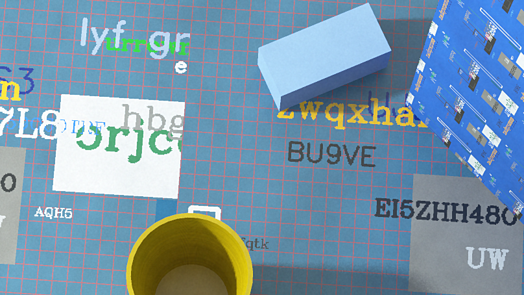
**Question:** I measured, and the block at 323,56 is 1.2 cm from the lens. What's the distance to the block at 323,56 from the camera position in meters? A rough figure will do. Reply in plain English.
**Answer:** About 1.2 metres, going by the photo. Is 1.2 cm a typo?

